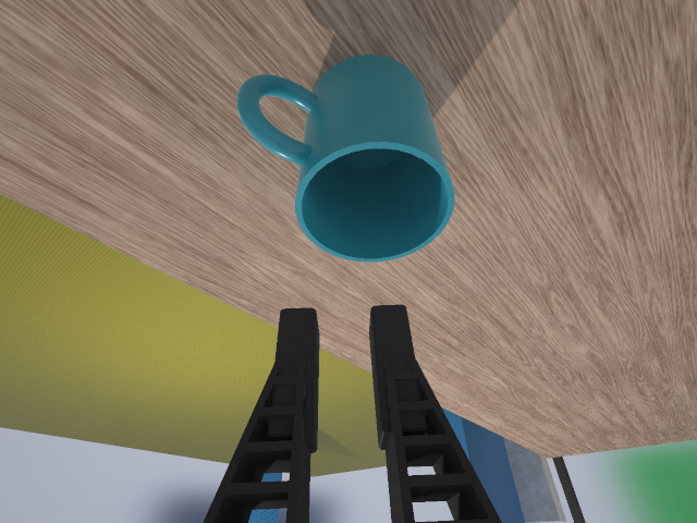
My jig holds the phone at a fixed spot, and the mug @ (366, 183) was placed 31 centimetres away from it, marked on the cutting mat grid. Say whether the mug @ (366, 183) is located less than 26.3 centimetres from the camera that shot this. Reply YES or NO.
NO.

